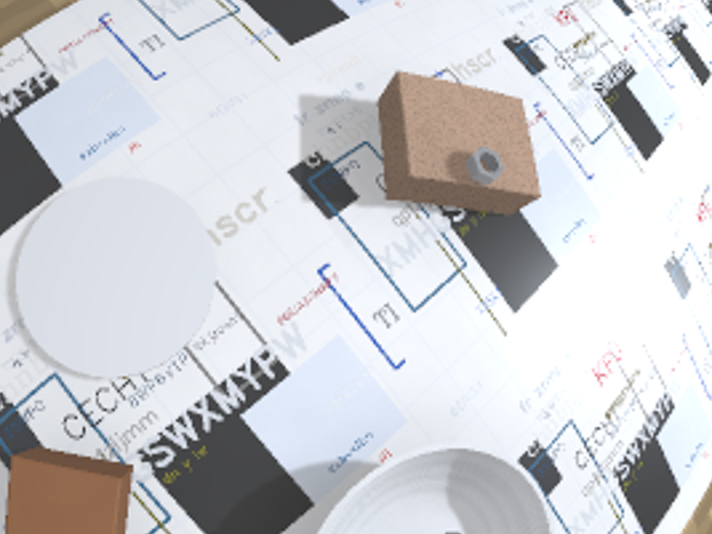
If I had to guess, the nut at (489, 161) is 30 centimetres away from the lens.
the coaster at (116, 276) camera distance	20.7 centimetres
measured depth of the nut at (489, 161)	24.7 centimetres
